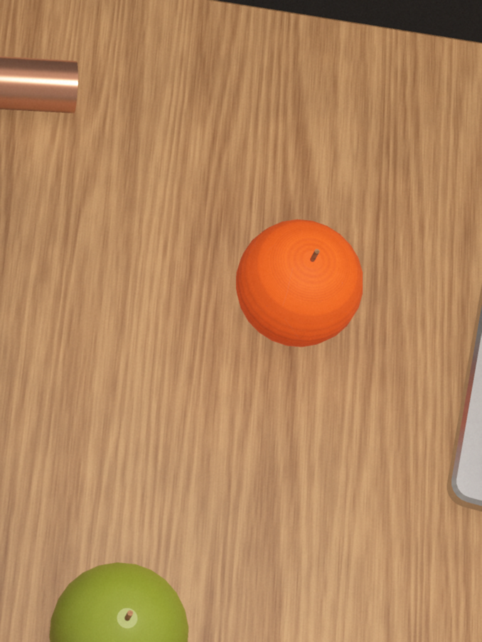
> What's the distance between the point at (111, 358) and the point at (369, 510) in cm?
~14.8 centimeters
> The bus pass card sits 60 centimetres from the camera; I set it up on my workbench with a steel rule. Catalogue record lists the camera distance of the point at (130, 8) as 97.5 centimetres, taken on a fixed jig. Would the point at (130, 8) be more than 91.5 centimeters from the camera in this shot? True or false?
true
